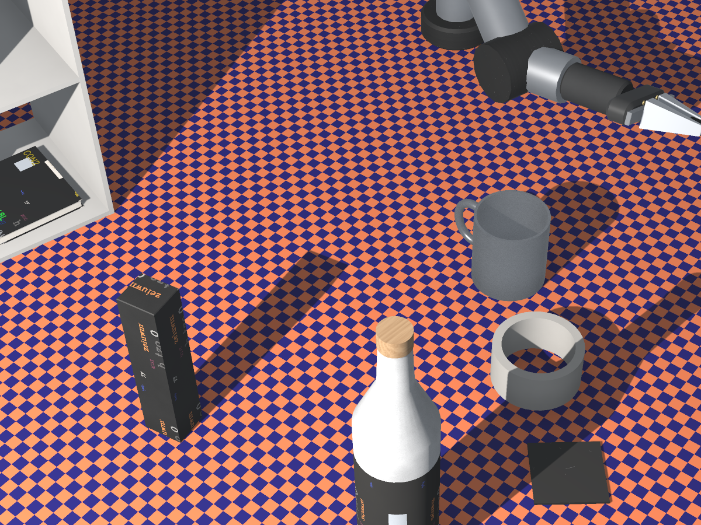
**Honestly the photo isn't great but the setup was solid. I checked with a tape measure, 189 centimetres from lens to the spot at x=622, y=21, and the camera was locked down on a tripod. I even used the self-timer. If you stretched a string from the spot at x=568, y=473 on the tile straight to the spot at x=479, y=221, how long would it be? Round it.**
32 centimetres

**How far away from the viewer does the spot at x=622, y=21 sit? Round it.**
189 centimetres

